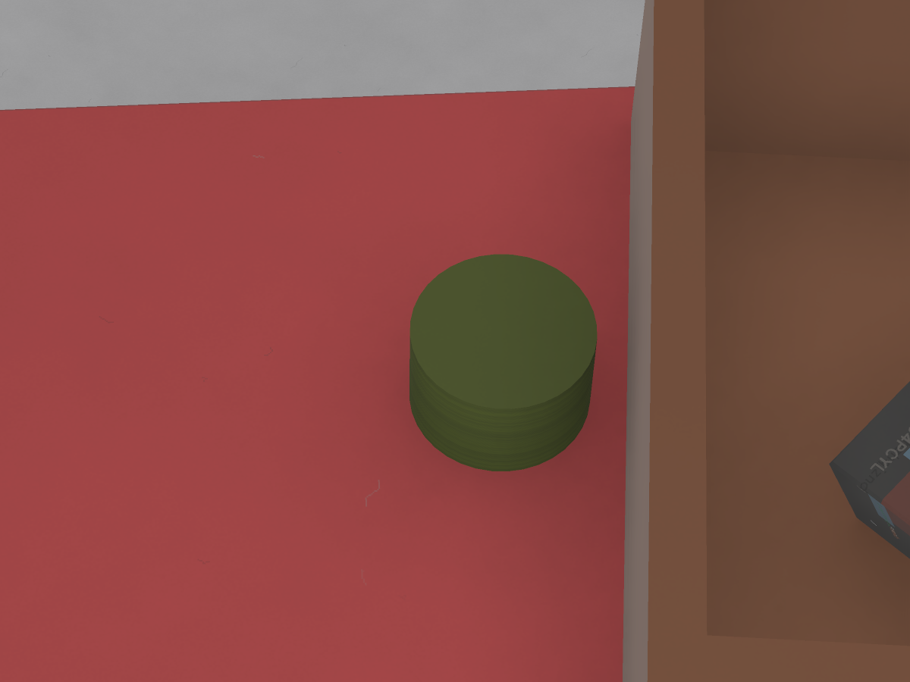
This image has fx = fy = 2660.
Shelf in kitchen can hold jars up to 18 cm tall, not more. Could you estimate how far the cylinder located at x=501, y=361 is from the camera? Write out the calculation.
Physical span ≈ 4.2 cm
Edge pixels: (409, 362), (594, 362)
Span in the image = 594 - 409 = 185 px
Distance from the camera = focal length * physical span / span in the image = 2660 * 4.2 / 185 = 60.4 cm
